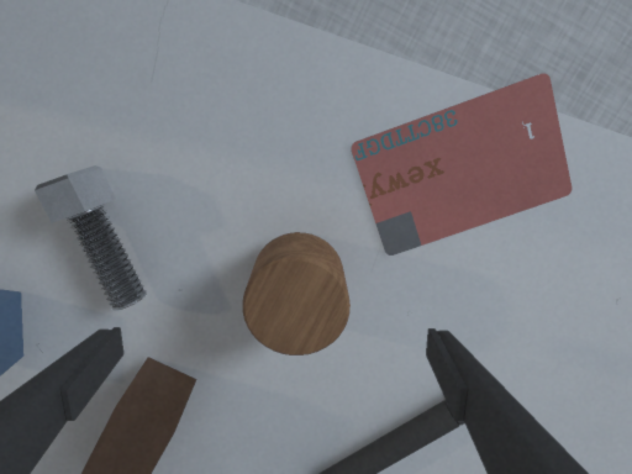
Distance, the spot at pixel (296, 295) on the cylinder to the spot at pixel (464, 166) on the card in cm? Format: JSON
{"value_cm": 9.2}
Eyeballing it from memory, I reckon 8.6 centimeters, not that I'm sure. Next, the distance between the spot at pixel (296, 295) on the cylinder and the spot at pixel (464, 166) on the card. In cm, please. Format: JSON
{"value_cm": 9.2}
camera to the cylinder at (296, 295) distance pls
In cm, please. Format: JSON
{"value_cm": 16.8}
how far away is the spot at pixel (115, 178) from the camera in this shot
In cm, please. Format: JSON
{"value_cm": 19.1}
